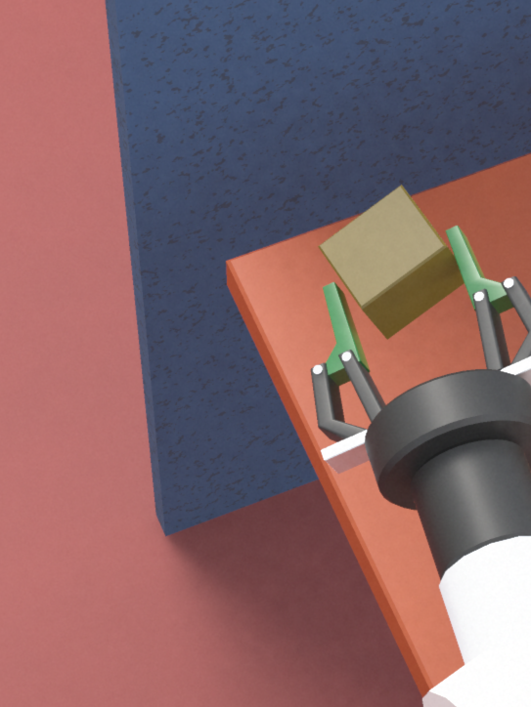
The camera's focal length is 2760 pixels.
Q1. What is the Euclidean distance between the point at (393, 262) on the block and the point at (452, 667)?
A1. Approx. 0.24 metres.

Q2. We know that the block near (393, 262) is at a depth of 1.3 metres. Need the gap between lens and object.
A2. 1.3 metres.

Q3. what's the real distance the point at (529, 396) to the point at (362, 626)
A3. Approx. 0.87 metres.

